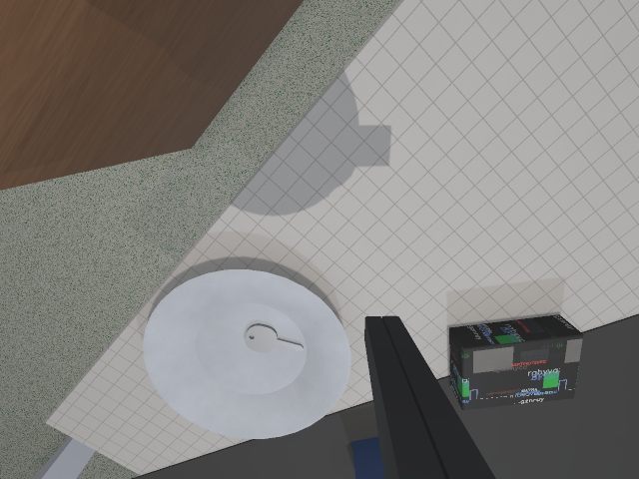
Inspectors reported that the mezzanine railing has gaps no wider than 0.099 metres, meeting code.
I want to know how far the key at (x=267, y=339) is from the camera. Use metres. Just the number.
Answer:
0.258
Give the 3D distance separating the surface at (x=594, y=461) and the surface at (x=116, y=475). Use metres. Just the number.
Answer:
2.146
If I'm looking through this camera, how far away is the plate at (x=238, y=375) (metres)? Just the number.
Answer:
0.274
